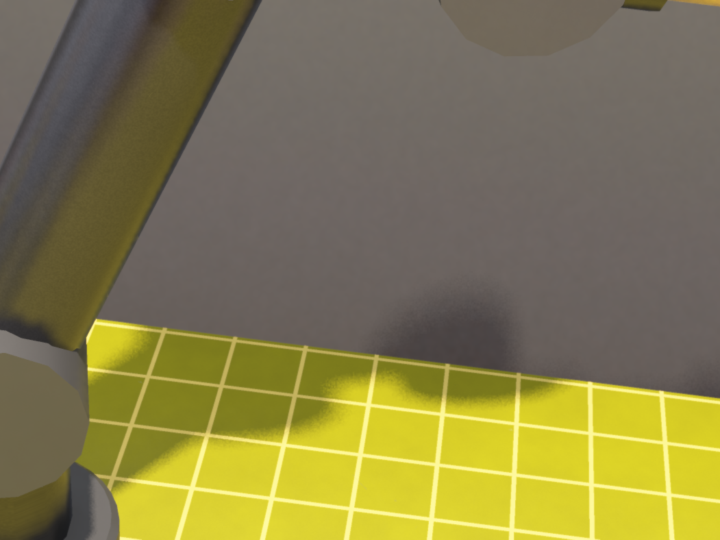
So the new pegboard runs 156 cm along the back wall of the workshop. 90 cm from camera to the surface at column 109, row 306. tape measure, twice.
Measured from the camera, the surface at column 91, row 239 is 49 cm away.
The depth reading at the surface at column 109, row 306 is 90 cm.
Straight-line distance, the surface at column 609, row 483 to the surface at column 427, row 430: 8 cm.
